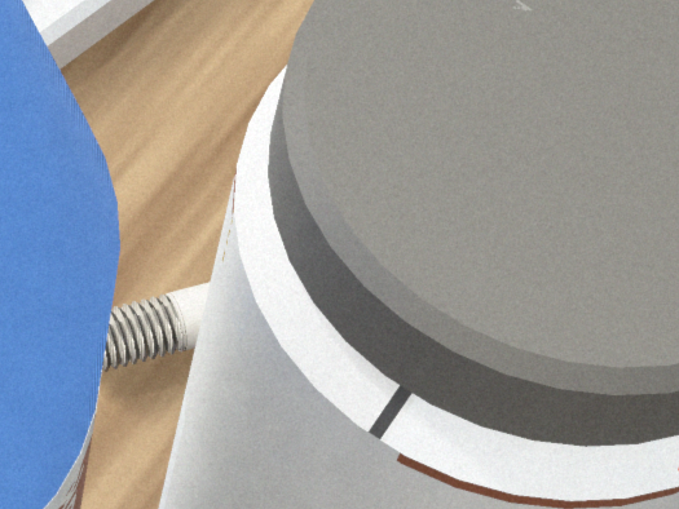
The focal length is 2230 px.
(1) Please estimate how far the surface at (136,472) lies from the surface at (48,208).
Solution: 0.165 m.
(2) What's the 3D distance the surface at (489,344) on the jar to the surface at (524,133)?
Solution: 0.026 m.
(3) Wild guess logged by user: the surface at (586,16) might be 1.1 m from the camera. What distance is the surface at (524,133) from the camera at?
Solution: 0.232 m.
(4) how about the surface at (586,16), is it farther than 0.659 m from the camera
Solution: No.
